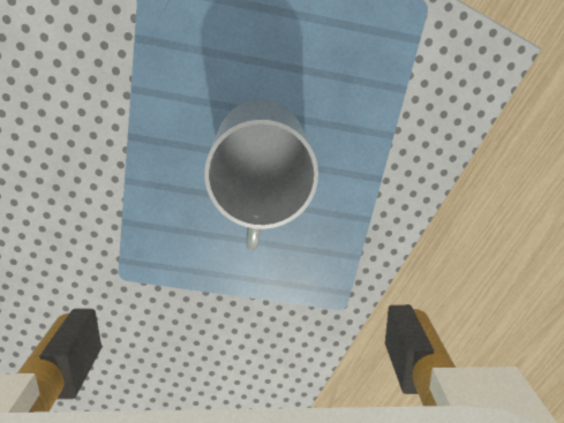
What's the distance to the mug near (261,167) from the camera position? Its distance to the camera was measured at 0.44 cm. I think there's been a mix-up: it looks like 0.438 meters, not 0.44 cm.
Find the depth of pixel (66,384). 0.134 meters
